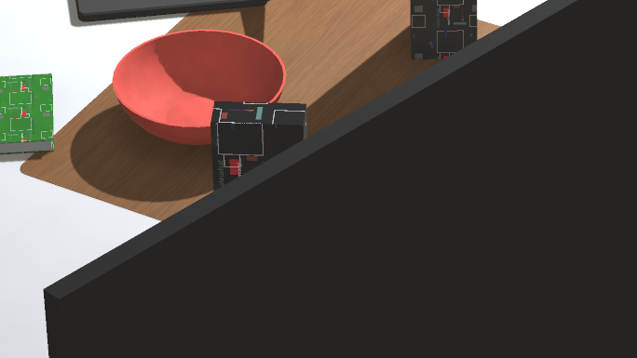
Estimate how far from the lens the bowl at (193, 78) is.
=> It's about 3.95 metres away.
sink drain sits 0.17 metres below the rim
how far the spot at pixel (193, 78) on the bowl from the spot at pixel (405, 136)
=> I get 0.78 metres.
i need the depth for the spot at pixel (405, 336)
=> Its depth is about 3.34 metres.
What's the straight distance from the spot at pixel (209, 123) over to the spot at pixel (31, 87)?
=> They're about 0.2 metres apart.
